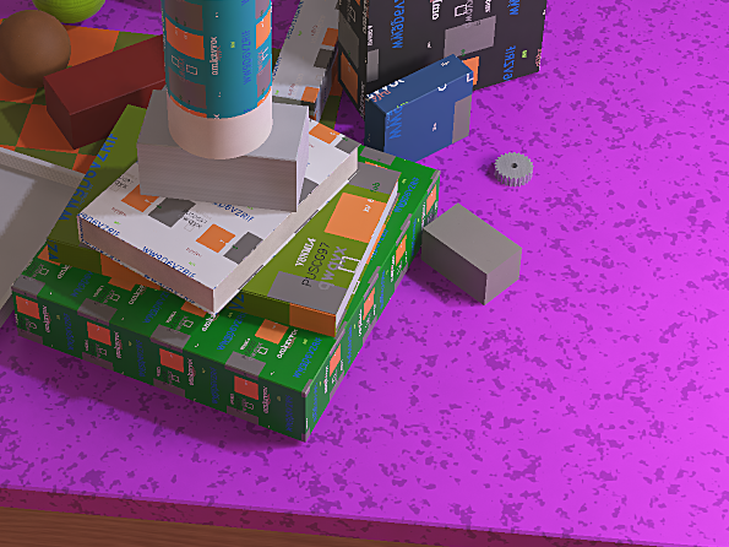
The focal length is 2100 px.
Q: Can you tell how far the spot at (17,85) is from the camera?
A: 1.77 m.
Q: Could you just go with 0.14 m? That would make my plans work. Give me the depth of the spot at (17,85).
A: 1.77 m.
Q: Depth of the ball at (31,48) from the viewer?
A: 1.75 m.
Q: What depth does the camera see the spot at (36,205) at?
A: 1.7 m.
